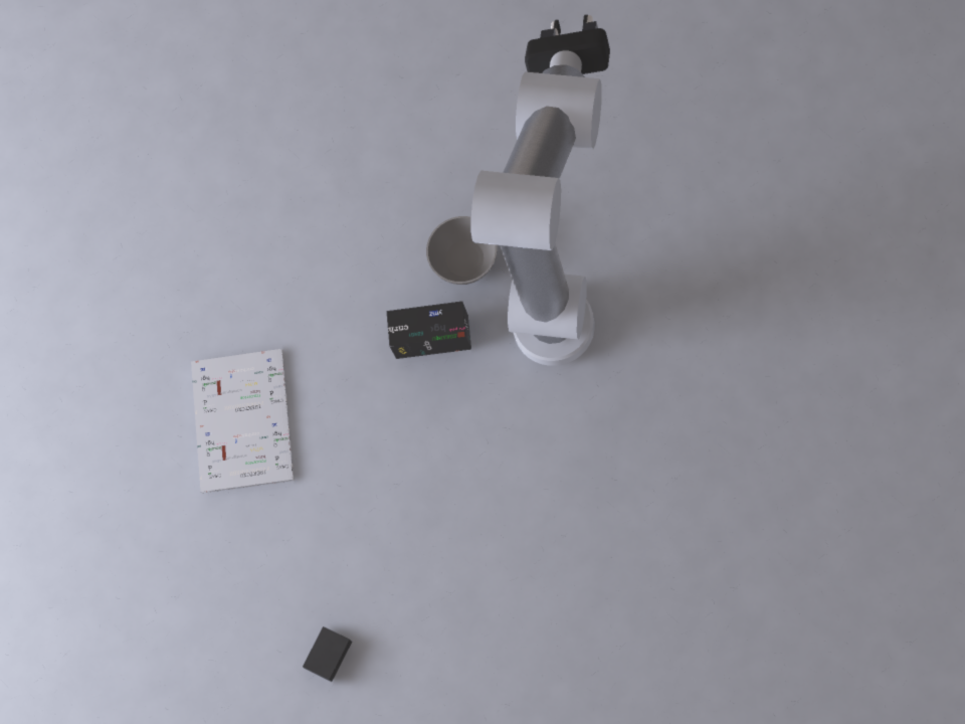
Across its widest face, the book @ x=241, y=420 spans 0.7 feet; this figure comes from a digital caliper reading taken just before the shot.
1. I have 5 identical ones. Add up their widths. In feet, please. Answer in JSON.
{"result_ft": 3.5}
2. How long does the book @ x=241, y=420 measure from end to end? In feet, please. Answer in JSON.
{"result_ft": 1}
